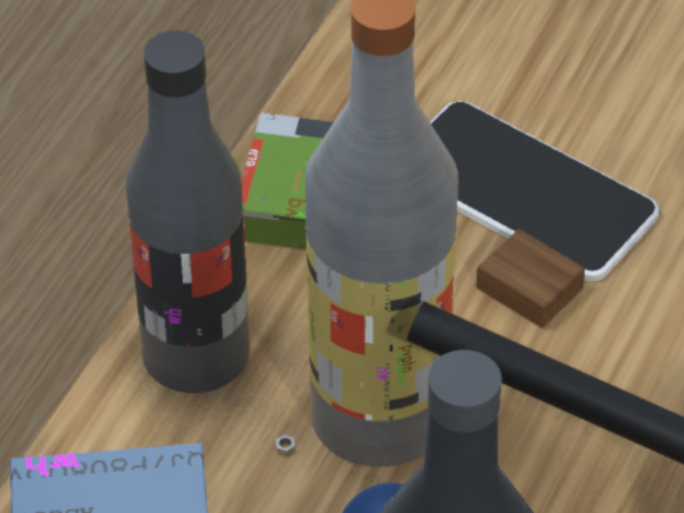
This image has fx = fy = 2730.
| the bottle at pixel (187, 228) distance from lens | 1.4 meters. |
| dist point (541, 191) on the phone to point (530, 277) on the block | 0.08 meters. |
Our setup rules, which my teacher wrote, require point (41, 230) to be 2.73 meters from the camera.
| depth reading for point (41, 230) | 2.82 meters. |
